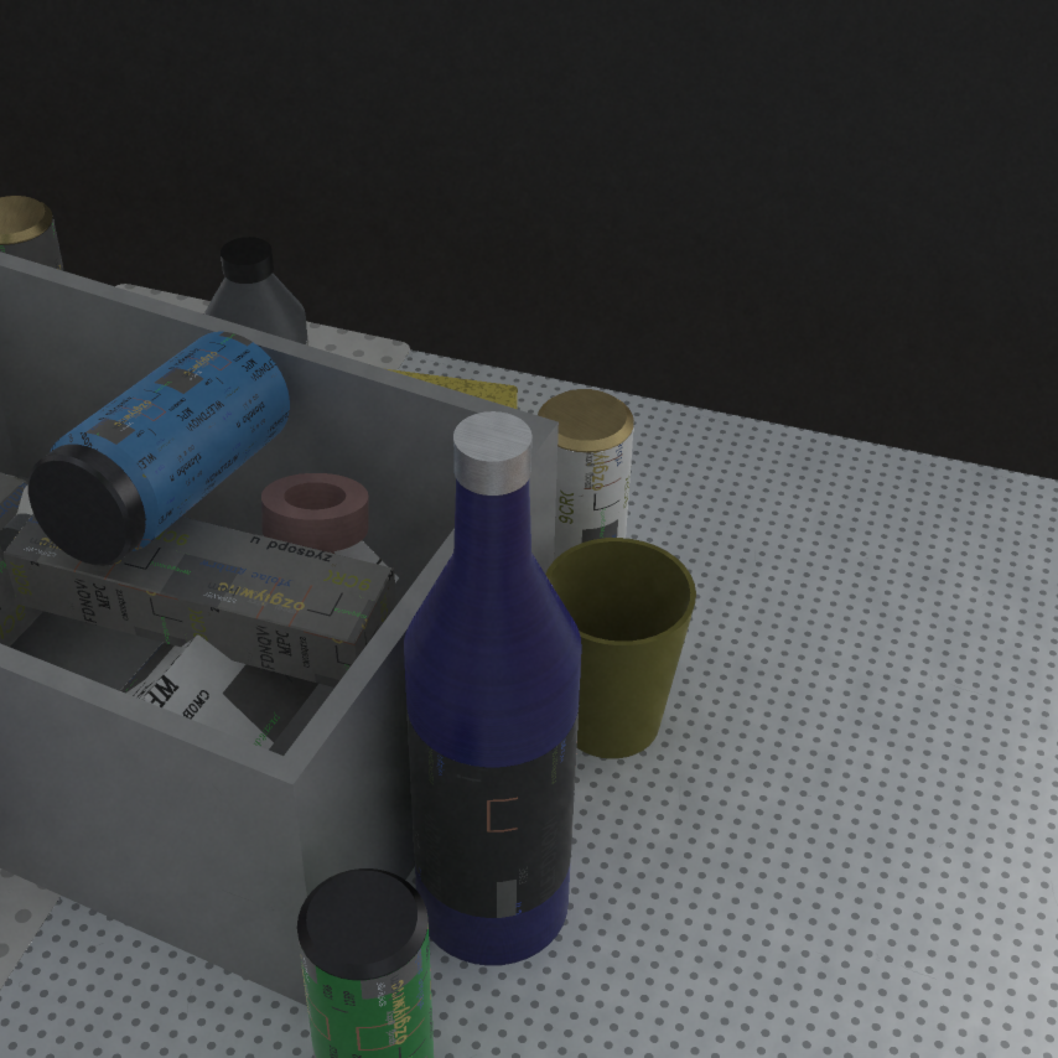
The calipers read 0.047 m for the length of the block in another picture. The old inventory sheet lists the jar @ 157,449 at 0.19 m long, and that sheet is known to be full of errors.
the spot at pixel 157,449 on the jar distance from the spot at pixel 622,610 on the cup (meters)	0.269
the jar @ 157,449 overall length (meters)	0.149
